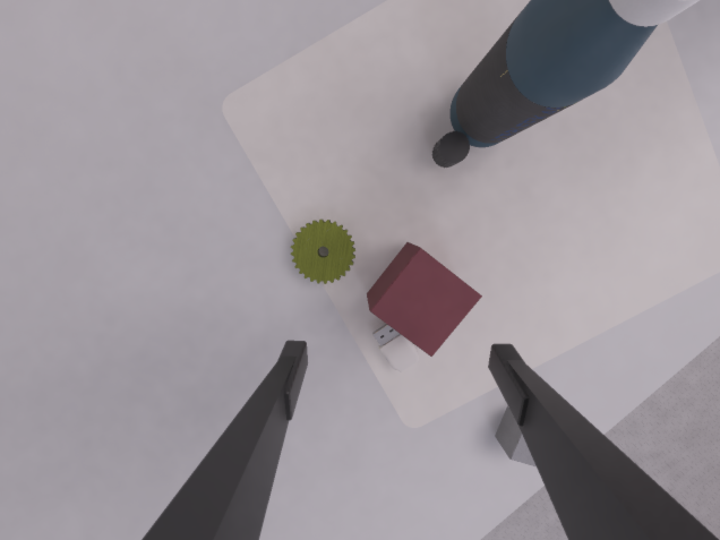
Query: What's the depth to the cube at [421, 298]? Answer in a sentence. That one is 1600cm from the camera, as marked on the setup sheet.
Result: It looks closer to 21.2cm, so I'd double-check that 1600cm.
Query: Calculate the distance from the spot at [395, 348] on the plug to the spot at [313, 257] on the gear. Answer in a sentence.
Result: The distance is about 9.5cm.
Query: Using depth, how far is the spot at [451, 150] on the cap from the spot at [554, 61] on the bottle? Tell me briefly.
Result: roughly 9.6cm
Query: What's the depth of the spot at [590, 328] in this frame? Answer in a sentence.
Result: It's 27.2cm away.
